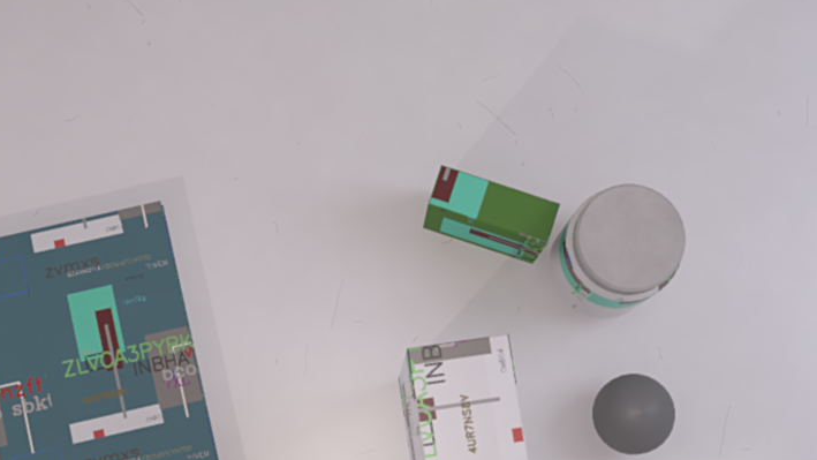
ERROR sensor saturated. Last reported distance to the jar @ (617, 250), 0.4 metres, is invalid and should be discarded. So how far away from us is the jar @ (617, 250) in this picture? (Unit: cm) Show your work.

True span ≈ 7.5 cm
Endpoints: (576, 211), (657, 292)
Span in the image = sqrt((657 - 576)^2 + (292 - 211)^2) = 115 px
Focal length ≈ 1190 px
Distance from the camera = focal length * true span / span in the image = 1190 * 7.5 / 115 = 77.6 cm
